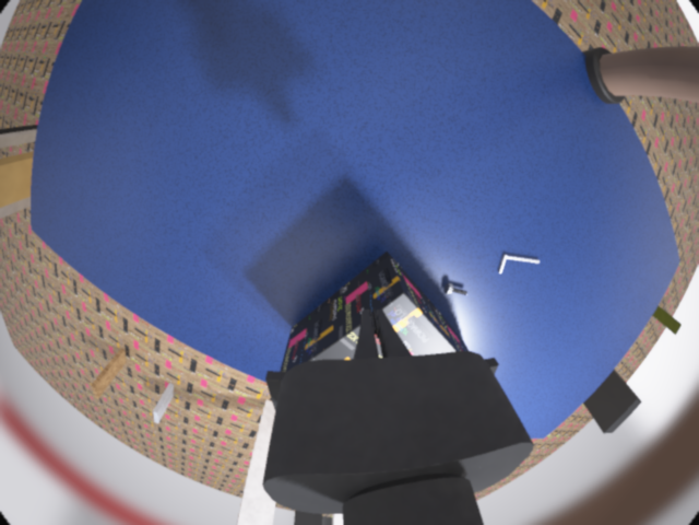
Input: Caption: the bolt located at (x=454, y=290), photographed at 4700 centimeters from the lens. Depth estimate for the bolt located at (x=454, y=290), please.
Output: Roughly 31.3 centimeters. The 4700 centimeters figure must have the wrong number or unit.
